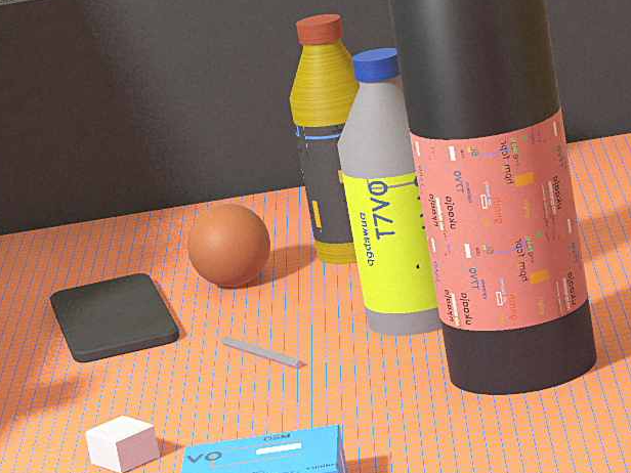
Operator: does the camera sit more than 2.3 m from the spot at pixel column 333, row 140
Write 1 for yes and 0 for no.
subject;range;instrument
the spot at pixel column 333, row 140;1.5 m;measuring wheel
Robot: 0.
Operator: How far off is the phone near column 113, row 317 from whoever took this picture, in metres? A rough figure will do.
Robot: That's 1.5 m.
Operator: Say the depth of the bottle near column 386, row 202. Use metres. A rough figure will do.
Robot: That's 1.4 m.
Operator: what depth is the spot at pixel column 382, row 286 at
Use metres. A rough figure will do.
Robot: The camera is 1.4 m from the spot at pixel column 382, row 286.
